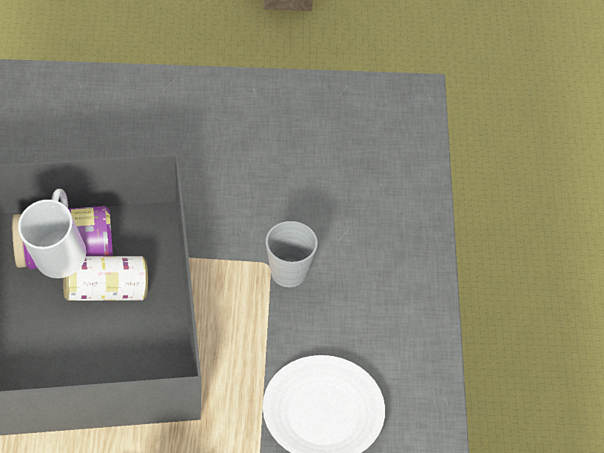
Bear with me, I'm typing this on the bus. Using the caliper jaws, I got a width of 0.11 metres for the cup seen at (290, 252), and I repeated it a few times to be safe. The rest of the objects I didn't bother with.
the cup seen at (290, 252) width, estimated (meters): 0.11
